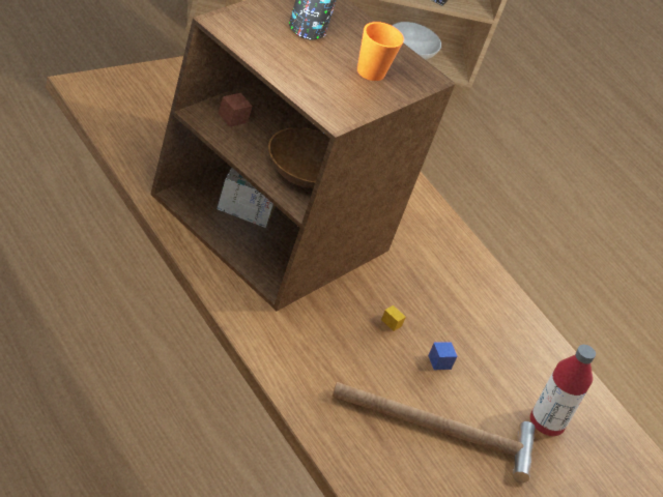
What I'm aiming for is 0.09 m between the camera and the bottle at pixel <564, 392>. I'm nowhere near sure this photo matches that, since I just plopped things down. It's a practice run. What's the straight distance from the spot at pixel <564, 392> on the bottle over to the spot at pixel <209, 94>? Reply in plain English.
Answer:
I'd say 0.78 m.
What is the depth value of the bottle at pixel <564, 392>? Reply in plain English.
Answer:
Close to 2.33 m.
